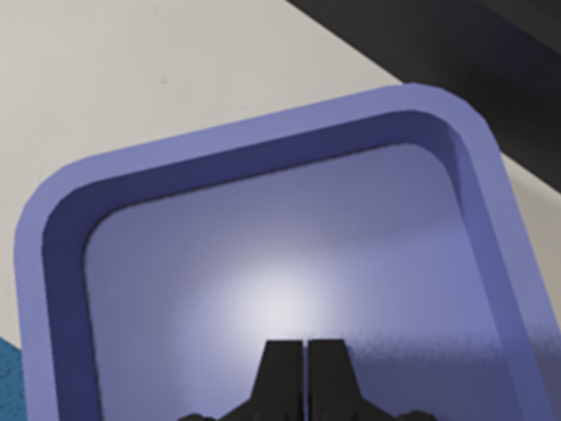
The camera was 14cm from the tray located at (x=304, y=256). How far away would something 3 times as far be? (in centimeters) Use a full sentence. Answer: That comes to 42cm.
